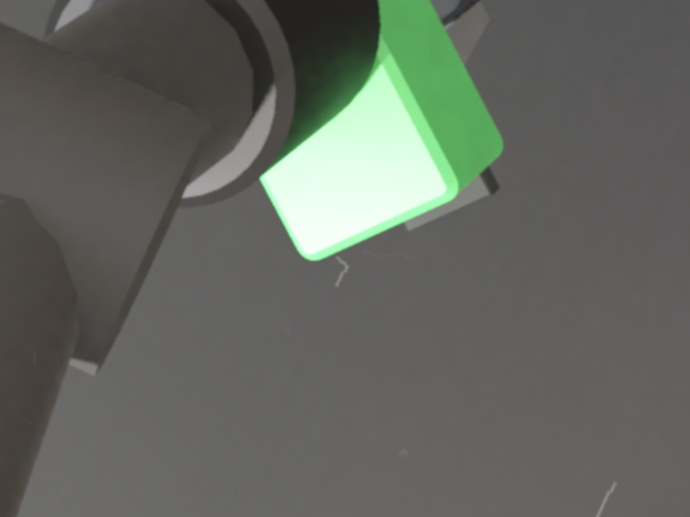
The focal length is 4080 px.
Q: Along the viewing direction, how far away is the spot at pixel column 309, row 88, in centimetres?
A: 82
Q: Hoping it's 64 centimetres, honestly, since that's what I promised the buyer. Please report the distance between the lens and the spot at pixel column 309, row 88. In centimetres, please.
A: 82
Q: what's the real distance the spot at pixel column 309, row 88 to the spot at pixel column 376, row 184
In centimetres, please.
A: 6
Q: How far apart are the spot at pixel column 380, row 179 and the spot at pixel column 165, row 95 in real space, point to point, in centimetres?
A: 11
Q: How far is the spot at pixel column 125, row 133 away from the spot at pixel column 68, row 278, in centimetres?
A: 3
